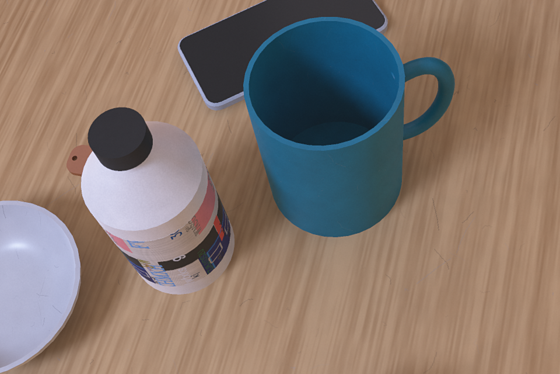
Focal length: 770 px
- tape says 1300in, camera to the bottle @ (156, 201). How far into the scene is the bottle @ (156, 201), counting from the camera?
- I think there's been a mix-up: it looks like 15.9in, not 1300in.
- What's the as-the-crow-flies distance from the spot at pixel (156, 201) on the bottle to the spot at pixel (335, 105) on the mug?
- Around 6.5in.
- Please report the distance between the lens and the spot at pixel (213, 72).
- The camera is 22.2in from the spot at pixel (213, 72).
